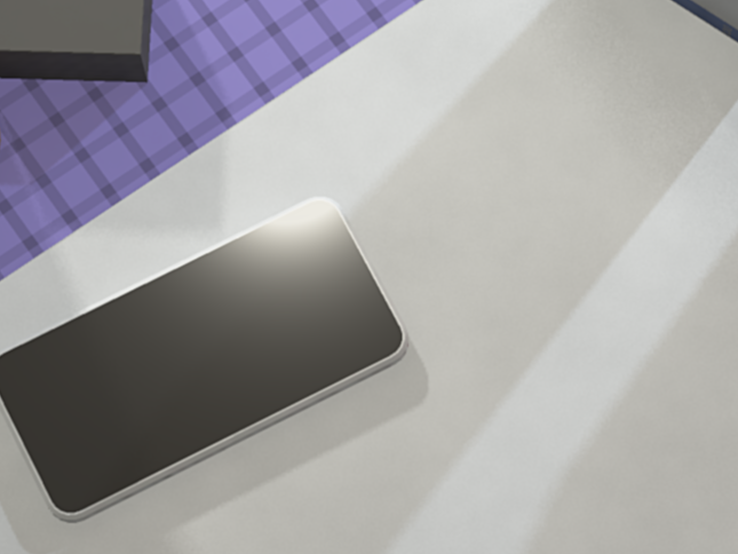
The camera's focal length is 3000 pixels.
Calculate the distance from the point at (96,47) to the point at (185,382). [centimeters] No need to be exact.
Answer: About 13 cm.
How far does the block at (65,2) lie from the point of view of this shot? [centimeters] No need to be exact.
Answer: About 109 cm.
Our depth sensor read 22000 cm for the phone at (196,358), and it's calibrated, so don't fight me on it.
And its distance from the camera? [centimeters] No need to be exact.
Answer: It looks closer to 107 cm, so I'd double-check that 22000 cm.
